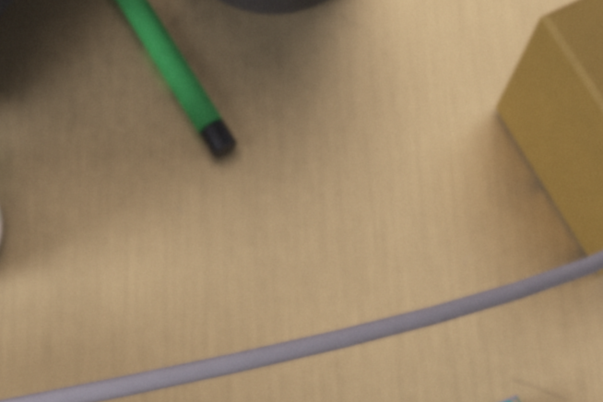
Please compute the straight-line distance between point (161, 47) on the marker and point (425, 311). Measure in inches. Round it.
It comes to 11 in.
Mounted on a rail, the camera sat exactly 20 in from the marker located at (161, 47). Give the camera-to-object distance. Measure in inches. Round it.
The camera is 20 in from the marker located at (161, 47).
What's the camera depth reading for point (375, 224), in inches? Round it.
The camera is 20 in from point (375, 224).
